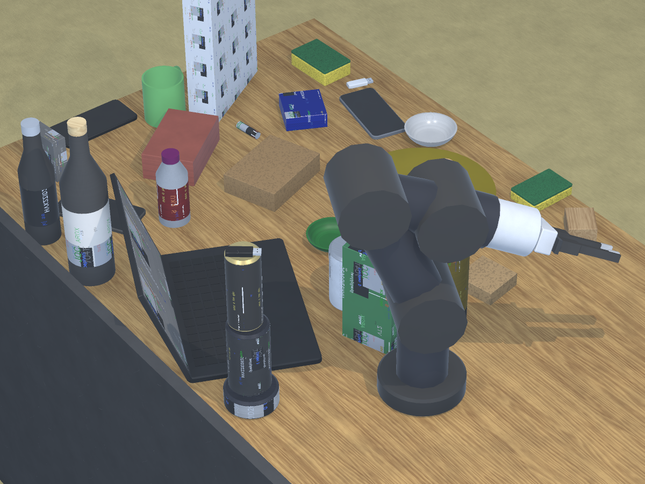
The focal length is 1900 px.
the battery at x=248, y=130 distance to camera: 11.3 ft
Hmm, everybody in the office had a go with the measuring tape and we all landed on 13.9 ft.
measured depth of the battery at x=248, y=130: 13.9 ft
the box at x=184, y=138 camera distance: 13.5 ft
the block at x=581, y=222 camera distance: 12.9 ft
